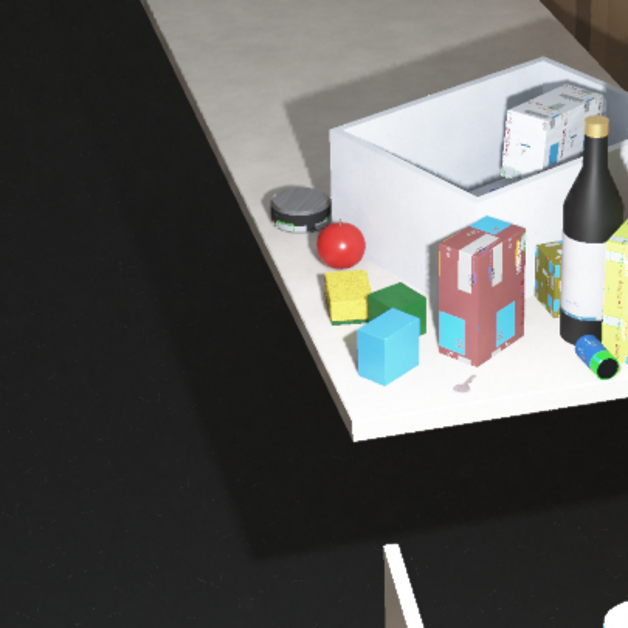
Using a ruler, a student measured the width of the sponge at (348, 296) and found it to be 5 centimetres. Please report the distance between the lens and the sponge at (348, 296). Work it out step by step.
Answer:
Physical size ≈ 5.0 cm (your figure)
Opposite edges: (326, 299), (367, 296)
Size in pixels = sqrt((367 - 326)^2 + (299 - 296)^2) = 41 px
Focal length ≈ 2120 px
Depth = focal length * physical size / size in pixels = 2120 * 5.0 / 41 = 258.5 cm
